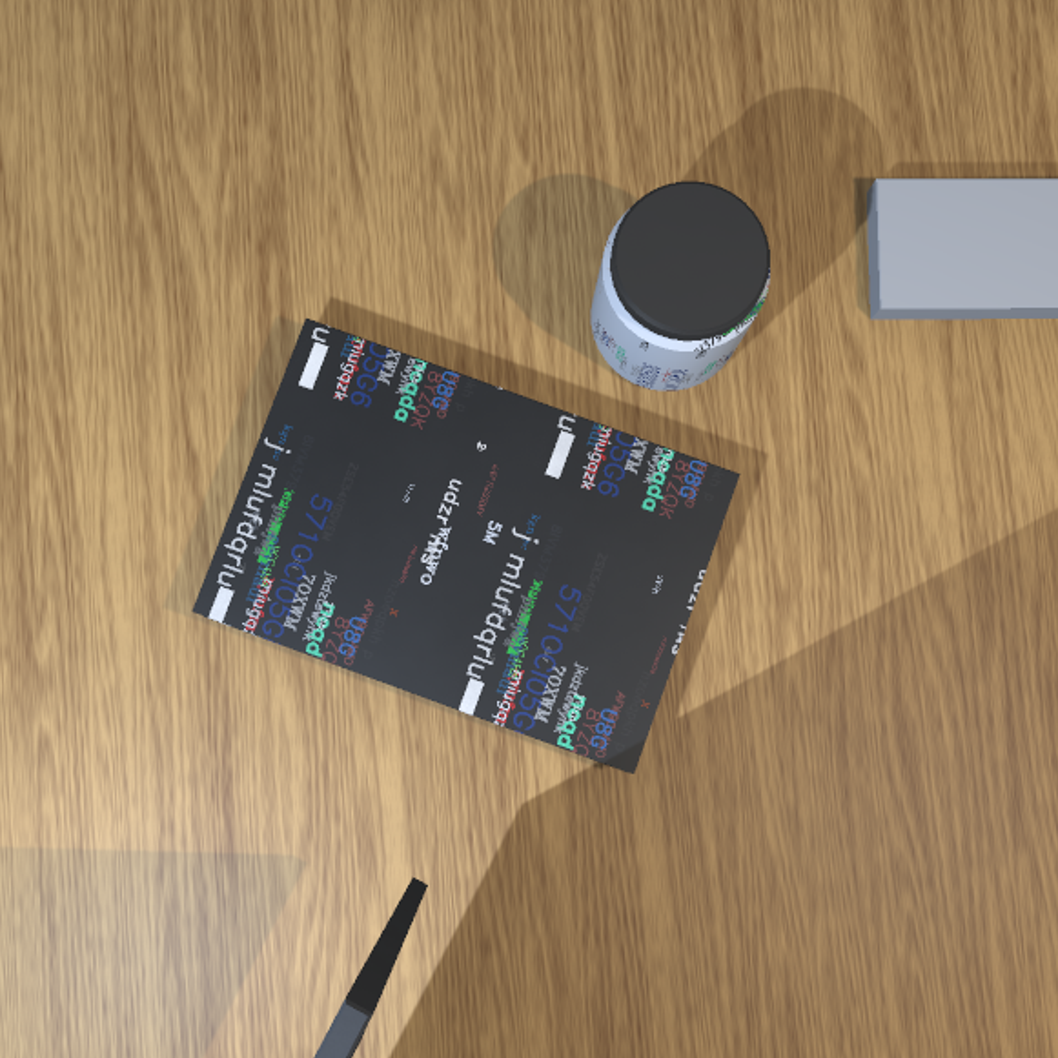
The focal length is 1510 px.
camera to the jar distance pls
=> roughly 730 mm
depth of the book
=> roughly 798 mm
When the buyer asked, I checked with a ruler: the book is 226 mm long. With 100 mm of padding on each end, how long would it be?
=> 426 mm
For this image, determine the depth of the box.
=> roughly 759 mm
